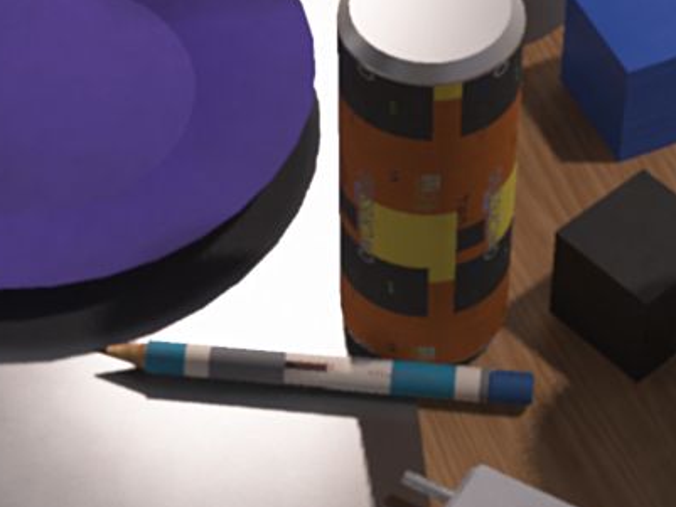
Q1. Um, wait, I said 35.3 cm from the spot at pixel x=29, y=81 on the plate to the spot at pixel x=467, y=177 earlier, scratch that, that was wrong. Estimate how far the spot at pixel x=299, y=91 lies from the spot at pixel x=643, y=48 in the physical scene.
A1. 11.4 cm

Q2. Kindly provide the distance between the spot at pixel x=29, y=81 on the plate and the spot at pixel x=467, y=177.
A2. 20.5 cm

